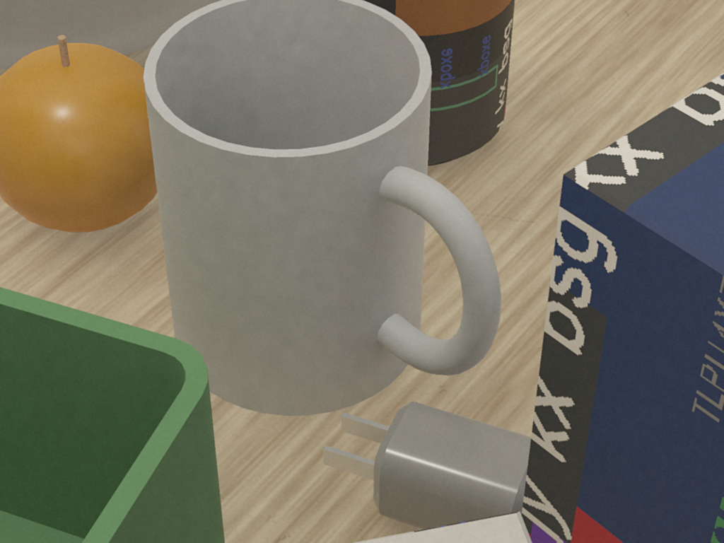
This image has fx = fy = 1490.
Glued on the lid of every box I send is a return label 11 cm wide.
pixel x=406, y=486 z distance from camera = 38.5 cm
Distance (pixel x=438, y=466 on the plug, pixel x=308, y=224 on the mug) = 7 cm
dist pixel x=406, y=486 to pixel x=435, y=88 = 15.3 cm
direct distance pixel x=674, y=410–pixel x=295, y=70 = 23.7 cm
